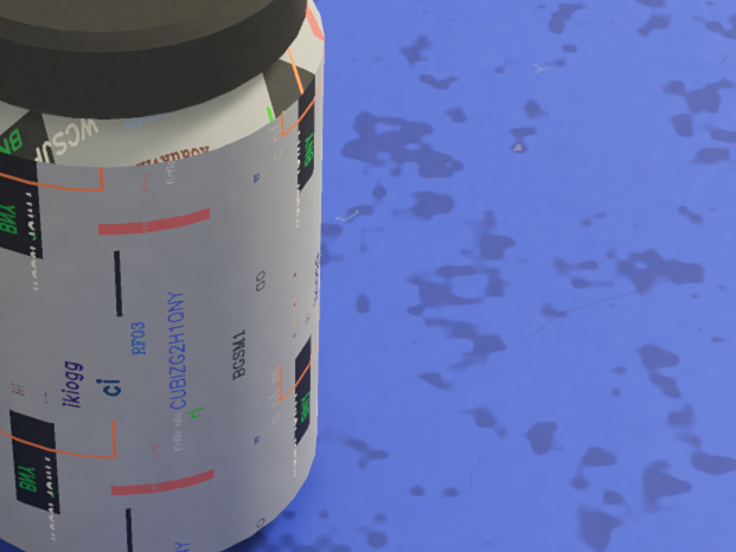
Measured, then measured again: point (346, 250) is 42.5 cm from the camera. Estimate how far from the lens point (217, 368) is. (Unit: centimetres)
34.5
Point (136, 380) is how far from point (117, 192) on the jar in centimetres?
3.1
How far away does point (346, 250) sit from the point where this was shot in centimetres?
42.5
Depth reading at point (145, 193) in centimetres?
32.2
